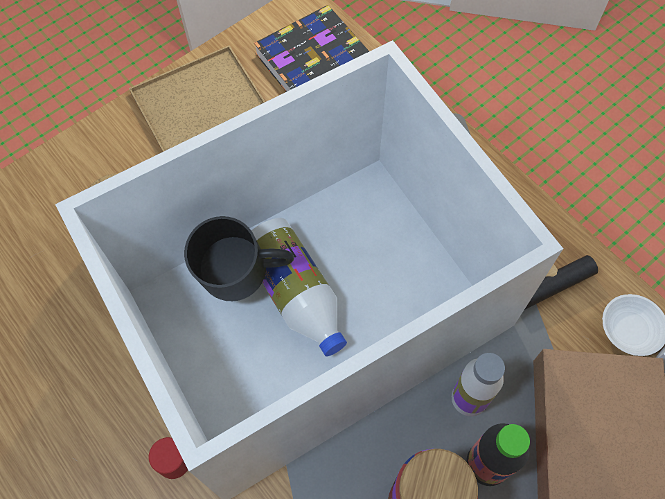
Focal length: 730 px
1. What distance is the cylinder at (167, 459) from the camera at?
About 79.9 centimetres
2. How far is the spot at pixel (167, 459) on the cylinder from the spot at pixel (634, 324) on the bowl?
About 57.7 centimetres
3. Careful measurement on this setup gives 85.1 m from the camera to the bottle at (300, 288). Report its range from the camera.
I think there's been a mix-up: it looks like 85.1 centimetres, not 85.1 m.
